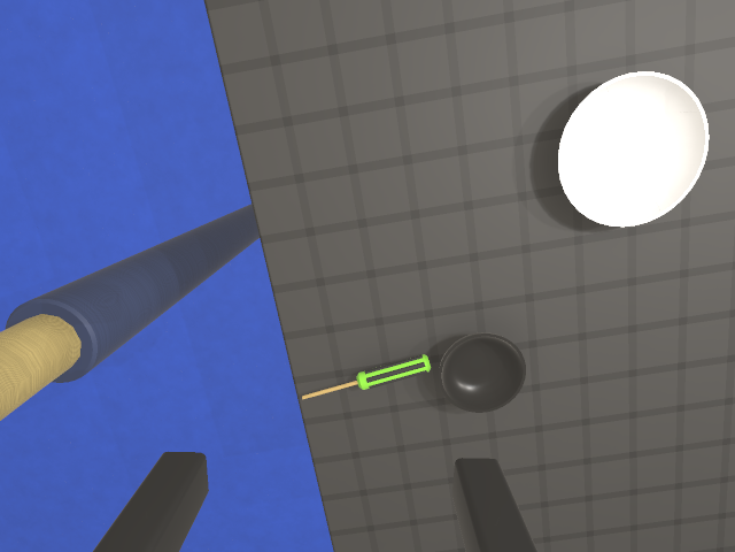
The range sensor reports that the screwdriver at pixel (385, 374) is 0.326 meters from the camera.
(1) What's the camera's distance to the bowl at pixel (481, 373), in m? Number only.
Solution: 0.338
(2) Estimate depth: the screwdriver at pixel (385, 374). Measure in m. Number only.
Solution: 0.326
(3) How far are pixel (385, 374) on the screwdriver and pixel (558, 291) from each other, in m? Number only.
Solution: 0.141
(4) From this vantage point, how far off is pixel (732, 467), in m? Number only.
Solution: 0.364
